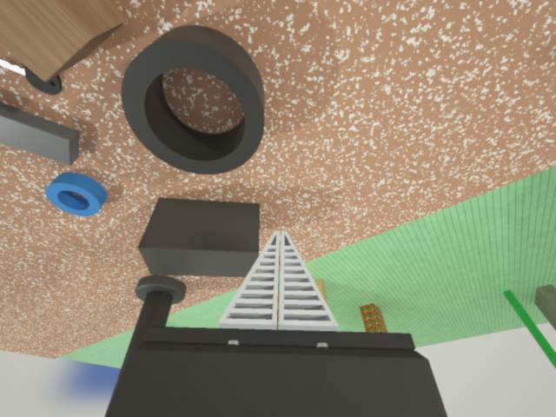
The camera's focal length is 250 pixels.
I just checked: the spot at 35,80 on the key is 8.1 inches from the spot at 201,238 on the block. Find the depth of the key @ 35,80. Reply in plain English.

Depth: 8.6 inches.

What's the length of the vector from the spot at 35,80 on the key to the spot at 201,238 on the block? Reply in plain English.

8.1 inches

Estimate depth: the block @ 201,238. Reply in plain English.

That's 11.4 inches.

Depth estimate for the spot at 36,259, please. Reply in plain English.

16.4 inches from the camera.

